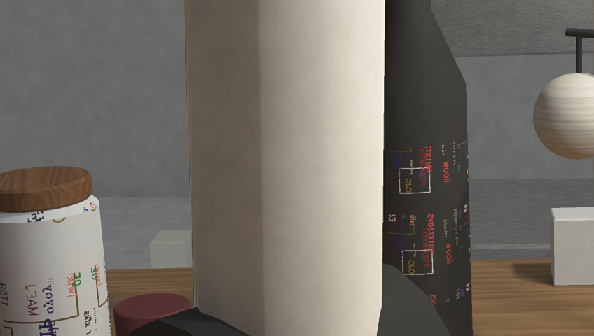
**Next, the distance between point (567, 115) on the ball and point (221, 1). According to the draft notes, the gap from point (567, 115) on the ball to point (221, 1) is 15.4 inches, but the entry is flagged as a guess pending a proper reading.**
~14.6 inches

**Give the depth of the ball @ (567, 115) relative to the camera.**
~29.2 inches

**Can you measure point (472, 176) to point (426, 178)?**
~121.5 inches

